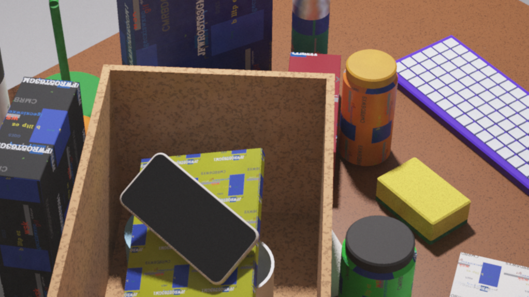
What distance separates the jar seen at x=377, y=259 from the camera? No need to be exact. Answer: roughly 128 centimetres
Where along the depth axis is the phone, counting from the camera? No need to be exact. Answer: roughly 128 centimetres
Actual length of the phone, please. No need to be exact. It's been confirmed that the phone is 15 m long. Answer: I think there's been a mix-up: it looks like 15 centimetres, not 15 m.
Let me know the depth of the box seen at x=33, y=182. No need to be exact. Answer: roughly 126 centimetres
